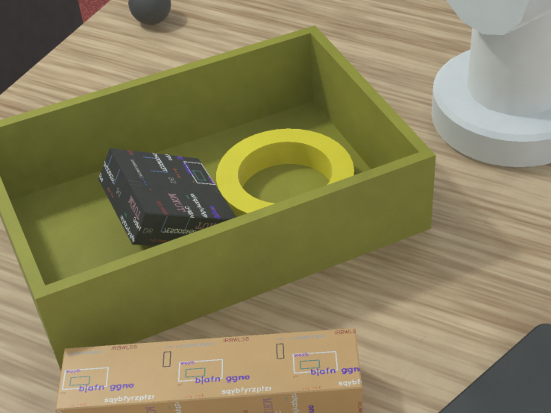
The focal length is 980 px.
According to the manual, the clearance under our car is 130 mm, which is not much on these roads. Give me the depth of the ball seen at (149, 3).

980 mm.

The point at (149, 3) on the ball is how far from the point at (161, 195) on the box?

316 mm.

